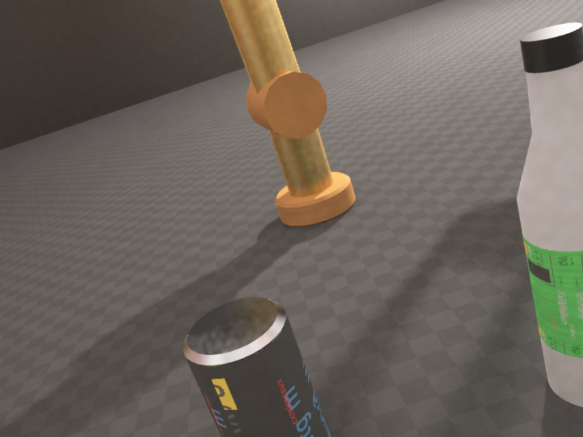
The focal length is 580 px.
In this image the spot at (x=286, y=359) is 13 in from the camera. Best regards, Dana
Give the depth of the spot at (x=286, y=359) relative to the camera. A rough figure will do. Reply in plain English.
The spot at (x=286, y=359) is at a depth of 13 in.

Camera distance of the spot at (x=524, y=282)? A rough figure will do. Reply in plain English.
Measured from the camera, the spot at (x=524, y=282) is 20 in away.

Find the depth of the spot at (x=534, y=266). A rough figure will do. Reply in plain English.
The depth of the spot at (x=534, y=266) is 14 in.

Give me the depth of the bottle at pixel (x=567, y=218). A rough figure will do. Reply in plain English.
The bottle at pixel (x=567, y=218) sits 12 in from the camera.

